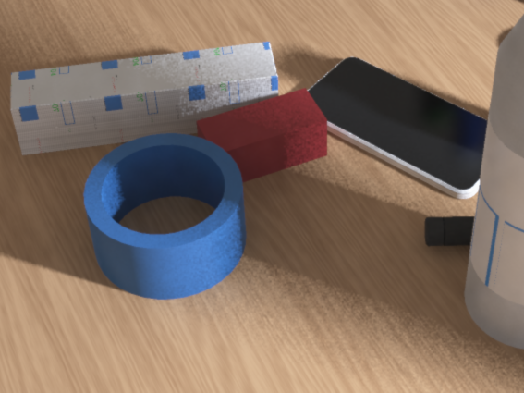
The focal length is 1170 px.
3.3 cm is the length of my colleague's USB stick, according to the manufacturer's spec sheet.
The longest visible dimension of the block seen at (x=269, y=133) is 7.1 cm.
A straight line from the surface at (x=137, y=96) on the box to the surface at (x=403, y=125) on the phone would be 18.4 cm long.
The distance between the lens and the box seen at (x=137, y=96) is 78.6 cm.
